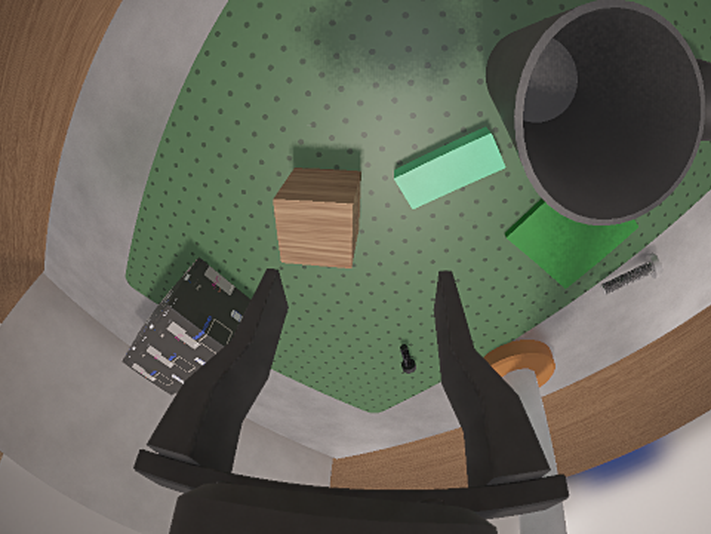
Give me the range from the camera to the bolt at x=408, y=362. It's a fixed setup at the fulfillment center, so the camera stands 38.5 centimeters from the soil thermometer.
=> The camera is separated from the bolt at x=408, y=362 by 33.4 centimeters.
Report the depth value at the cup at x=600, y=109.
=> The cup at x=600, y=109 is at a depth of 13.9 centimeters.
